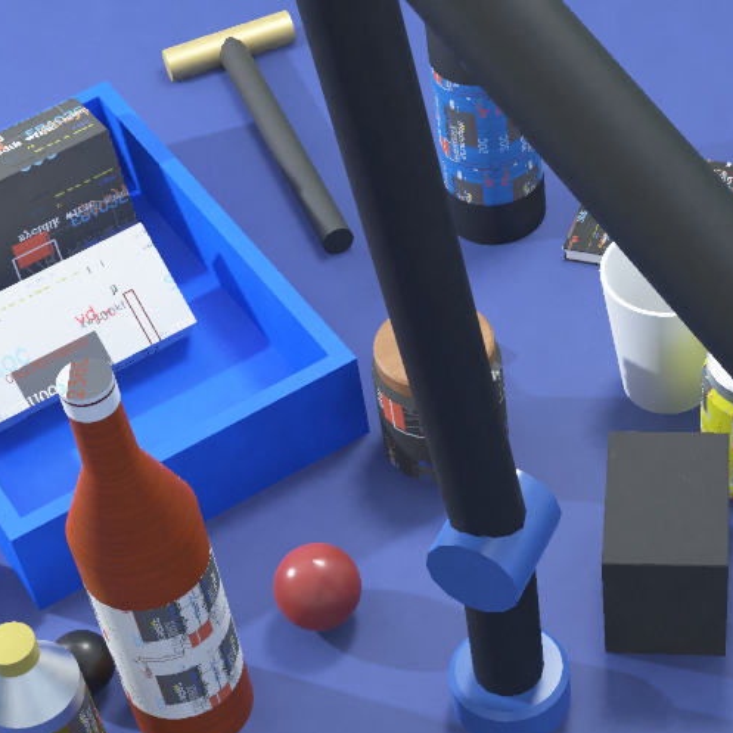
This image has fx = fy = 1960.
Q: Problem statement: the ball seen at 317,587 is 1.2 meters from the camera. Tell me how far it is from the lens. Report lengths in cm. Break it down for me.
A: Depth = 120.0 cm (given)
Answer: 120.0 cm
